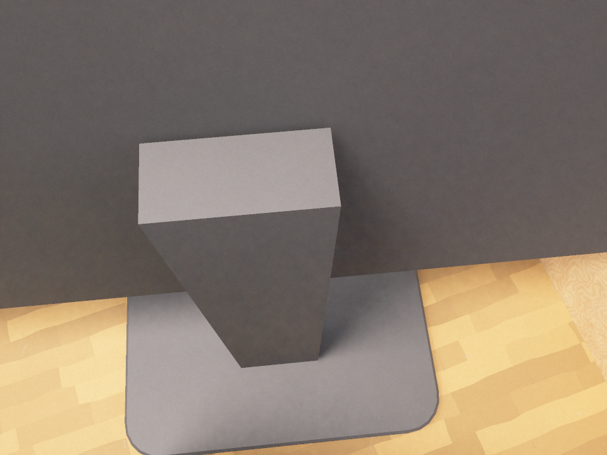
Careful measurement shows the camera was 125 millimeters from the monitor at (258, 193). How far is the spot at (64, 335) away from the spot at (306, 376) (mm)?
148 millimeters

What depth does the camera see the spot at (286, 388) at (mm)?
319 millimeters

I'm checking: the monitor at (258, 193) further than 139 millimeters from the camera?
no

